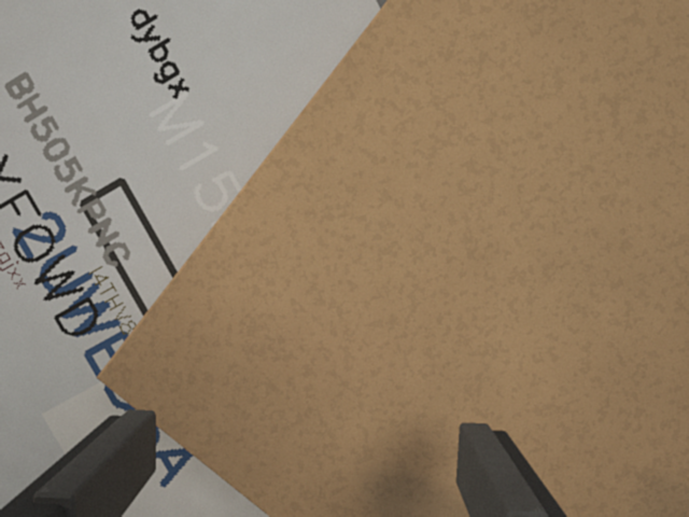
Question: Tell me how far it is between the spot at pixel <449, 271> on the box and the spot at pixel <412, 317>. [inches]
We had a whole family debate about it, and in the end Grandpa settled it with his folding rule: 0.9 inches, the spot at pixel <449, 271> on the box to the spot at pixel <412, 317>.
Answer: 0.9 inches

